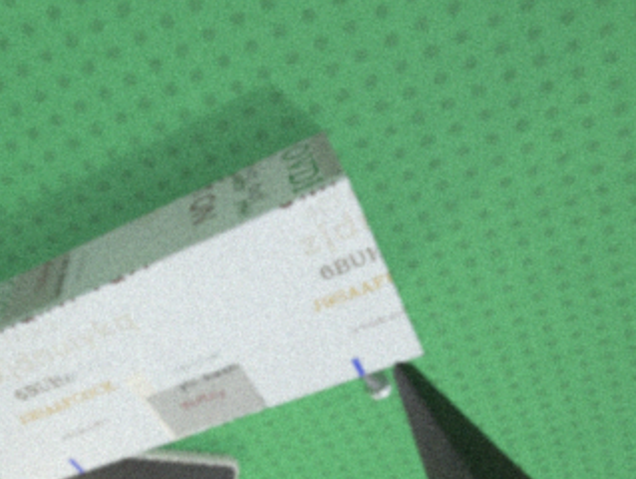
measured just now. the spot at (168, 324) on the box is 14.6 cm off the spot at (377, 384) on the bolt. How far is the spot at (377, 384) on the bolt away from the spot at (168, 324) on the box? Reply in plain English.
From the spot at (377, 384) on the bolt to the spot at (168, 324) on the box it is 14.6 cm.
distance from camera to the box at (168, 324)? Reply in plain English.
In camera coordinates, the box at (168, 324) has a depth of 27.3 cm.
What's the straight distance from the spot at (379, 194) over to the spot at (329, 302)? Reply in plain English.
The direct distance between the spot at (379, 194) and the spot at (329, 302) works out to 6.2 cm.
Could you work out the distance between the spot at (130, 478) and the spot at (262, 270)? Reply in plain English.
The segment joining the spot at (130, 478) and the spot at (262, 270) has a length of 21.5 cm.
